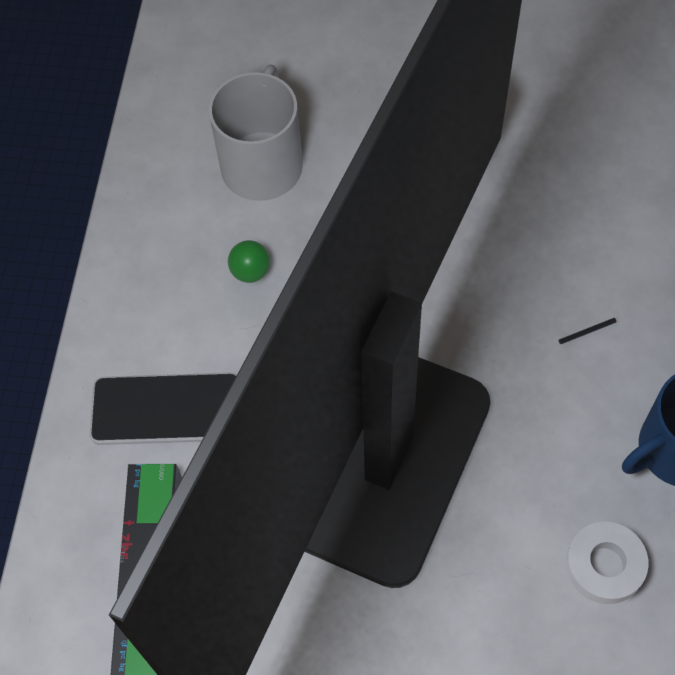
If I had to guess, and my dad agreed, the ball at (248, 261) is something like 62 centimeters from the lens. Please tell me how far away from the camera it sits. 119 centimeters
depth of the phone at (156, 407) 115.7 centimeters
